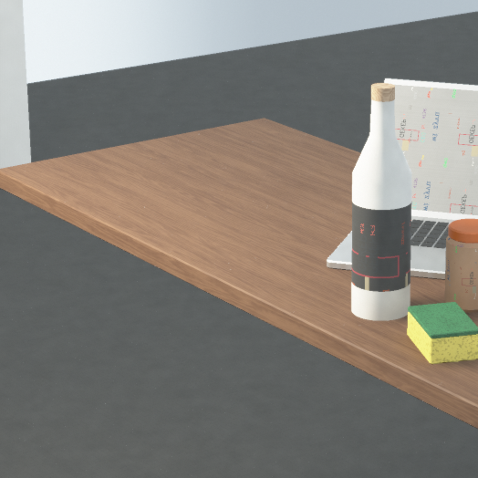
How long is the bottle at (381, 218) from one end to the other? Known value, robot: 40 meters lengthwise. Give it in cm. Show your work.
40 meters can't be right, so I'll go by the picture.
Distance from the camera: about 222.7 cm
Opposite edges: (381, 320), (382, 83)
Size in the image = sqrt((382 - 381)^2 + (320 - 83)^2) = 237 px
Focal length: about 1760 px
Real size = distance from the camera * size in the image / focal length = 222.7 * 237 / 1760 = 30.0 cm
